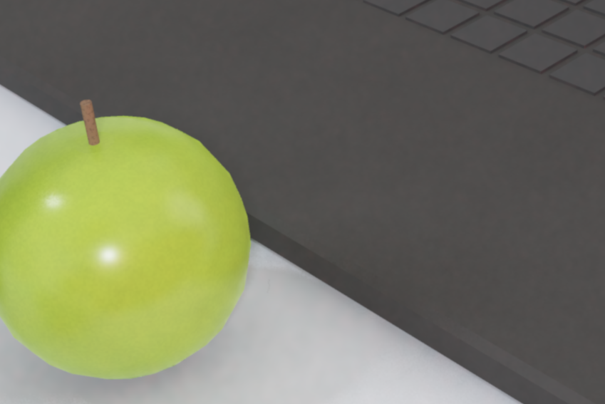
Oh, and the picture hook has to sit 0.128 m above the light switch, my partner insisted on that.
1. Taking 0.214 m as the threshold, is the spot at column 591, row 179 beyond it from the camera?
Yes.
